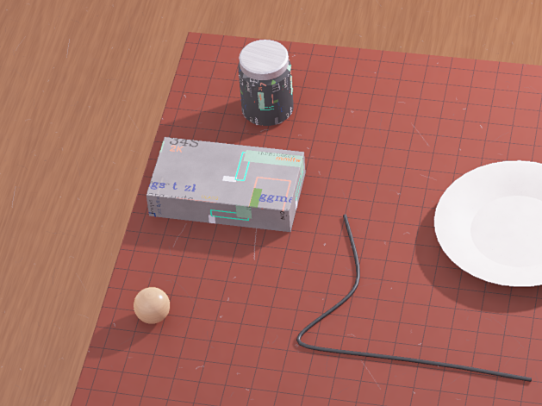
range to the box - 9.2 ft.
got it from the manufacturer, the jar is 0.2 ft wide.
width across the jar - 0.2 ft.
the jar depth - 8.8 ft.
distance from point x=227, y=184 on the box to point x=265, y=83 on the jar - 0.4 ft.
